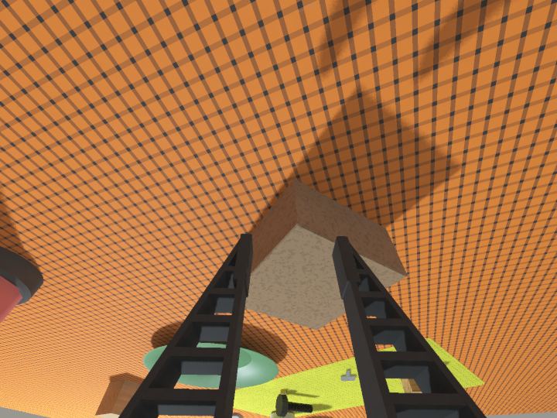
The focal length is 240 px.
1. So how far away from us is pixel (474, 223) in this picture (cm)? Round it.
20 centimetres.
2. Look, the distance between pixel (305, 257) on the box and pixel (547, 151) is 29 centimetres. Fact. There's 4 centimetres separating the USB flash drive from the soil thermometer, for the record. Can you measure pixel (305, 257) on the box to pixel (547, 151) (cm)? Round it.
29 centimetres.
